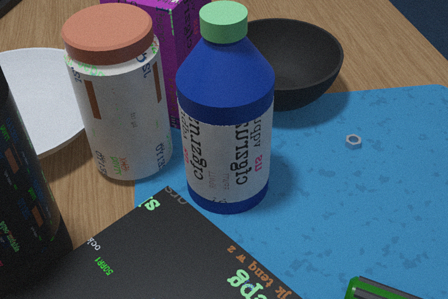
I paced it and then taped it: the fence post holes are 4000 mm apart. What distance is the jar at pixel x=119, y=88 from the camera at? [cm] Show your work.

True span ~ 6.7 cm
Edge pixels: (77, 103), (163, 78)
Span in pixels = sqrt((163 - 77)**2 + (103 - 78)**2) = 90 px
Focal length ~ 490 px
Depth = focal length * true span / span in pixels = 490 * 6.7 / 90 = 36.5 cm
